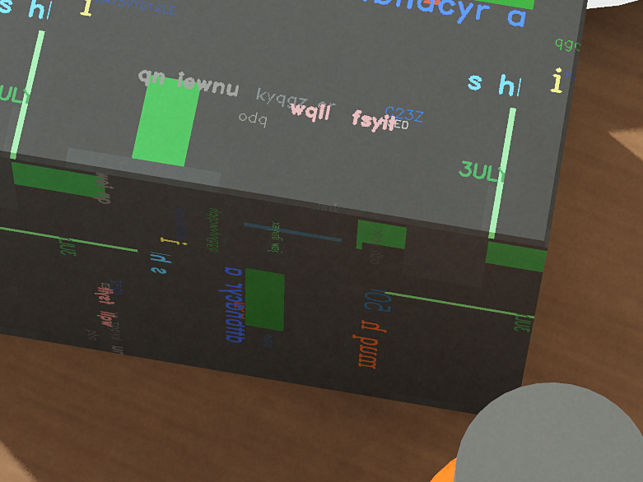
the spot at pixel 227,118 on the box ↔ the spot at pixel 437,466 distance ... 9.8 centimetres
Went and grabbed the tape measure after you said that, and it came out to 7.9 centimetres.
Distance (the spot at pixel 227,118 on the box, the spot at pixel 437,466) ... 7.9 centimetres
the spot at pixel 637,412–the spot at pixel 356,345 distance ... 4.9 centimetres
